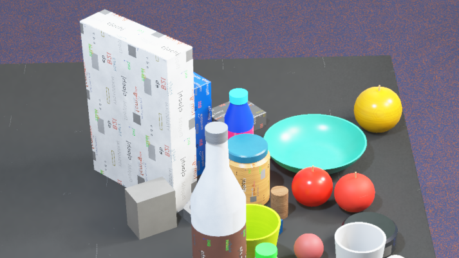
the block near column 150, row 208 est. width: 0.08 m
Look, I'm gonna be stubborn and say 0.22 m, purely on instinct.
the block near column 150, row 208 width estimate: 0.08 m
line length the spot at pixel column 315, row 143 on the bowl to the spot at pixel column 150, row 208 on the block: 0.37 m
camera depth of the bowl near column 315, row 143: 2.05 m
